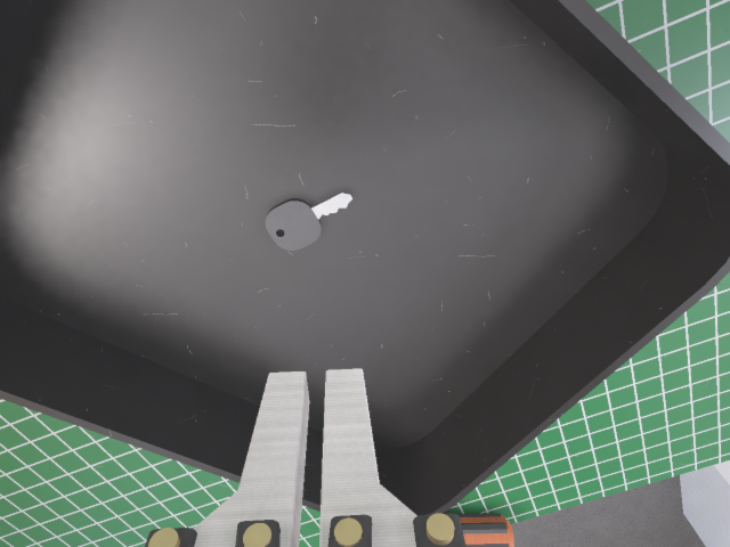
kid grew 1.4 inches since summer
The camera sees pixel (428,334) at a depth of 10.5 inches.
